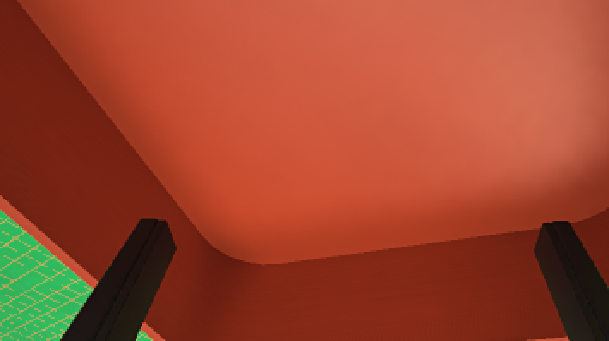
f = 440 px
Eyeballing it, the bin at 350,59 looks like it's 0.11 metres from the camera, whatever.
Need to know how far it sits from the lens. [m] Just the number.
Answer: 0.18
